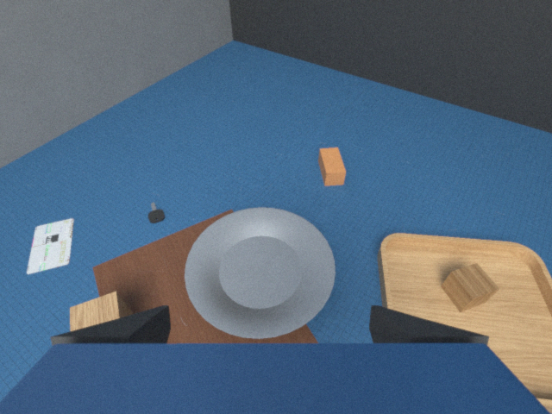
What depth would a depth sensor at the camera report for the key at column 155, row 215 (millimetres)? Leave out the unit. 508
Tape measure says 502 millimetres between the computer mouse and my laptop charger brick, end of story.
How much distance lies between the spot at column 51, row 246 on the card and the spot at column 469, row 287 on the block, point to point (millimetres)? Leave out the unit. 553
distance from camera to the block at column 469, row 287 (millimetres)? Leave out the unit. 385
